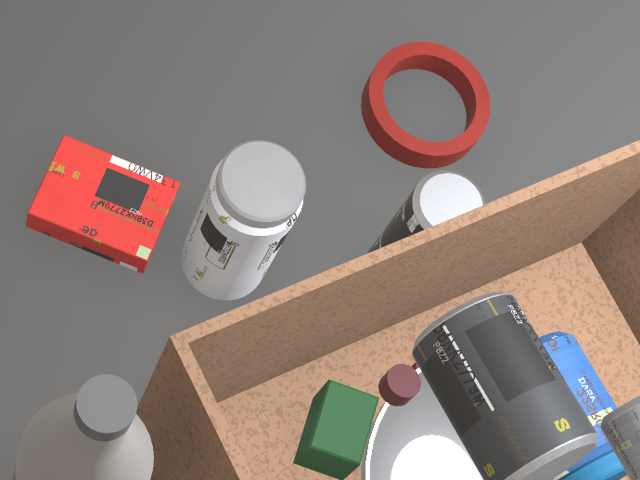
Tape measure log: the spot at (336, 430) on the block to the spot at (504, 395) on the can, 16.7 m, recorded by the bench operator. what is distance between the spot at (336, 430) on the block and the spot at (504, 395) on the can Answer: I think there's been a mix-up: it looks like 16.7 centimeters, not 16.7 m.
